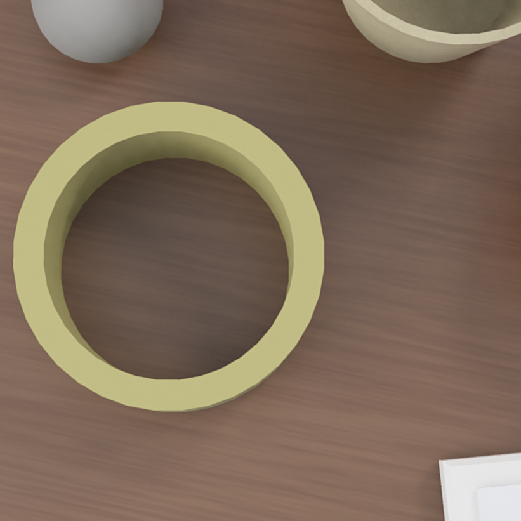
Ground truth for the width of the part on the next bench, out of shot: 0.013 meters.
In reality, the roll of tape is 0.094 meters wide.
